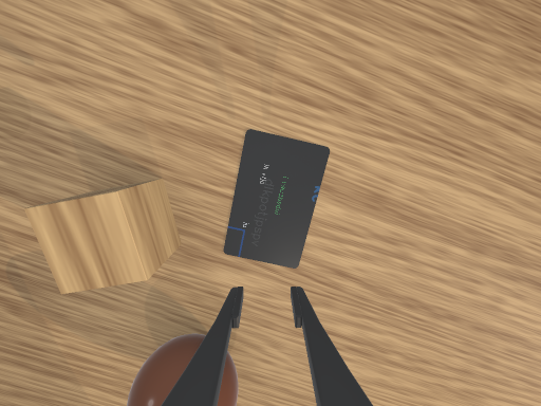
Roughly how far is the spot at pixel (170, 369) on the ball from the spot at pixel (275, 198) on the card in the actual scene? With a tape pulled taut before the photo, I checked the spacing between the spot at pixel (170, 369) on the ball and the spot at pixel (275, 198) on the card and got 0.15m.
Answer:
0.15m.
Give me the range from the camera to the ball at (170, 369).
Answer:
Around 0.174m.
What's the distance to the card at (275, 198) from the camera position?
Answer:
Around 0.201m.
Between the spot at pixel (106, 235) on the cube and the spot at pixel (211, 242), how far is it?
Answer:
Around 0.083m.
